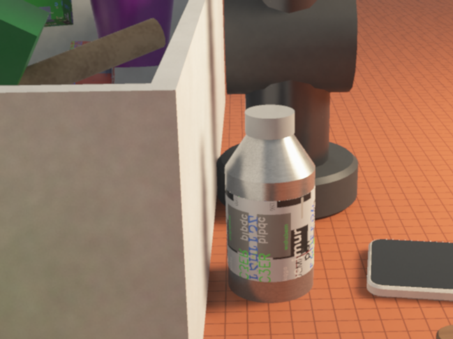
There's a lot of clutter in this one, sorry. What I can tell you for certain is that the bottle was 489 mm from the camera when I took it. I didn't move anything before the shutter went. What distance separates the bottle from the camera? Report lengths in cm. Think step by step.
Depth = 48.9 cm, as given
Answer: 48.9 cm
